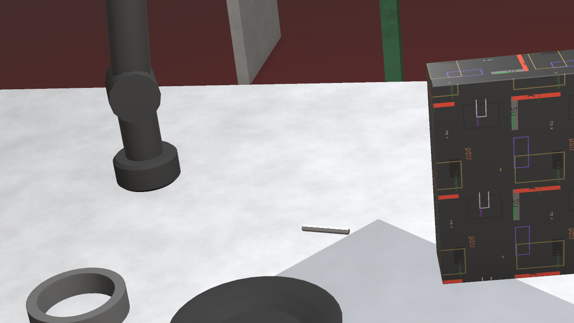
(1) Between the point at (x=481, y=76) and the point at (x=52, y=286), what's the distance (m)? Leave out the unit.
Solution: 0.466
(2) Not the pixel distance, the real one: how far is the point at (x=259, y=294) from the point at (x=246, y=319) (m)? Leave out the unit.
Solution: 0.031
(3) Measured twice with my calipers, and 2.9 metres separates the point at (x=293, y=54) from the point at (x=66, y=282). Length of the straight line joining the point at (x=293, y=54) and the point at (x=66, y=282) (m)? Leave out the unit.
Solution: 2.9
